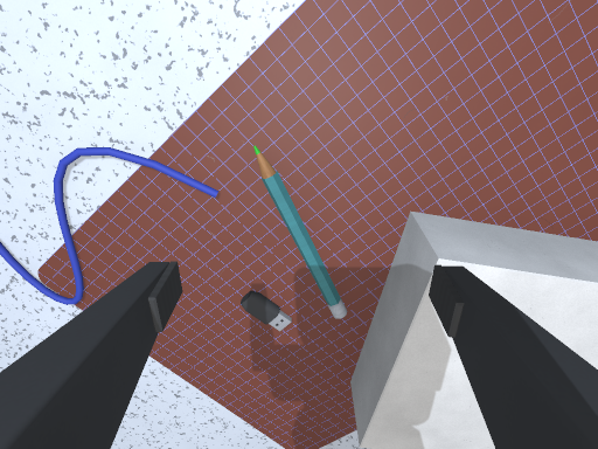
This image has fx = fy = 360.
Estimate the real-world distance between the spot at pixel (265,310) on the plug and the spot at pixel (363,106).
~5.6 inches

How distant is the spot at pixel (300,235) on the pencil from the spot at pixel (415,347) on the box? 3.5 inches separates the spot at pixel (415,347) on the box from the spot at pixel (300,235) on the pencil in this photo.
3.5 inches

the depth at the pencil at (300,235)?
~8.5 inches

